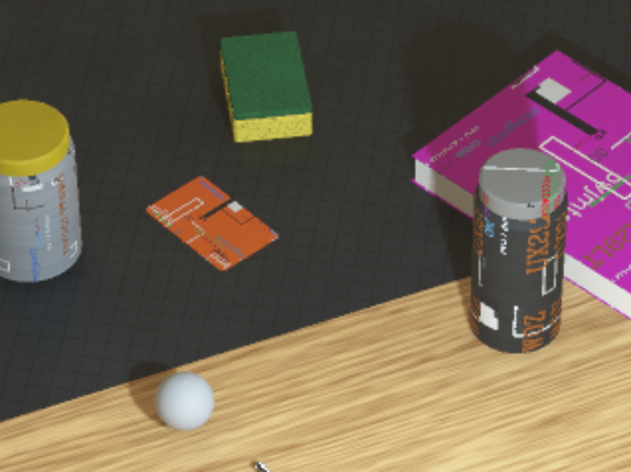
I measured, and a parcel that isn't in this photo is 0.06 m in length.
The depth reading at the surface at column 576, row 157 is 2.49 m.
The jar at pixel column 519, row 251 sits 2.3 m from the camera.
